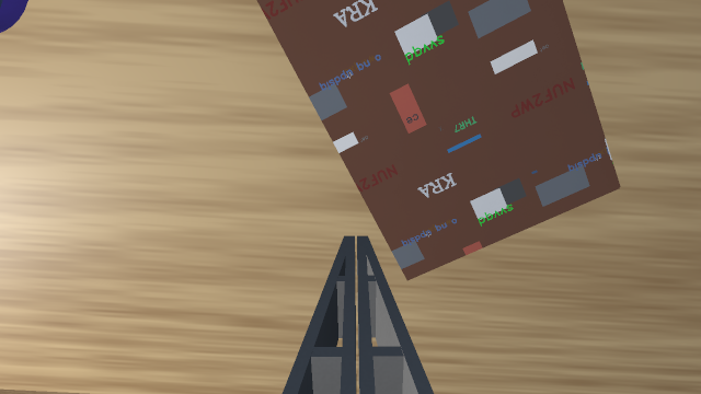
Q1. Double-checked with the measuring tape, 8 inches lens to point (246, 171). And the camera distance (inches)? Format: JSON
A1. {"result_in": 8}

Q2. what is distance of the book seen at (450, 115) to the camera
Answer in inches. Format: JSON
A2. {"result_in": 6.6}

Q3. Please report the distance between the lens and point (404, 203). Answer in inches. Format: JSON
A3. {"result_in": 7.1}

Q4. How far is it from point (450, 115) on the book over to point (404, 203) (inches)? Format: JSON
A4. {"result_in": 1.7}

